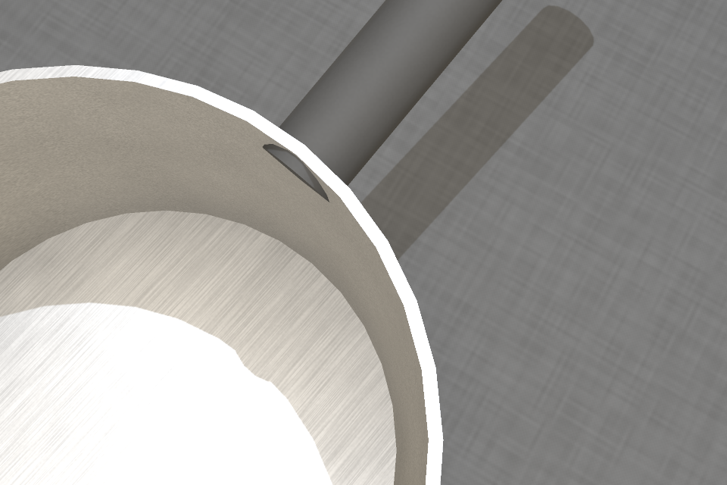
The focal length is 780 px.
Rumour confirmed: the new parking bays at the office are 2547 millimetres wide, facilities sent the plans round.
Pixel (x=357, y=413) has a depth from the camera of 250 millimetres.
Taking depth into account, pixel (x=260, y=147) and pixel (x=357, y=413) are 102 millimetres apart.
